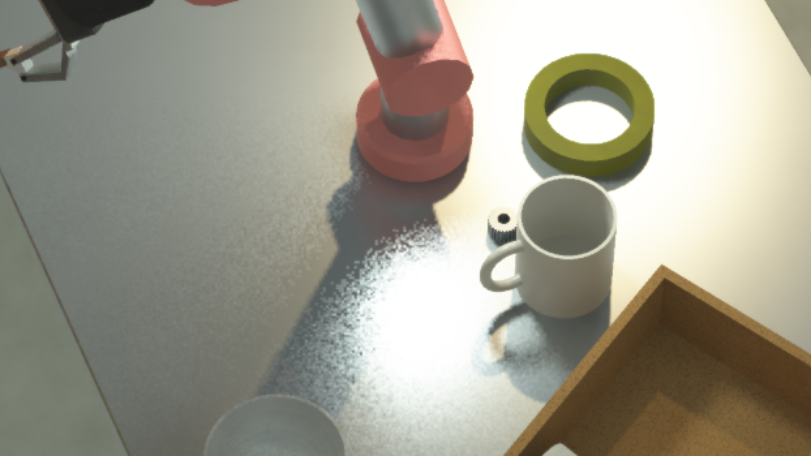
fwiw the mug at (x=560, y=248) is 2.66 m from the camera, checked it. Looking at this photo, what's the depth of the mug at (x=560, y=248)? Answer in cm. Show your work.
Depth ≈ 266.0 cm (given)
So the depth is 266.0 cm.
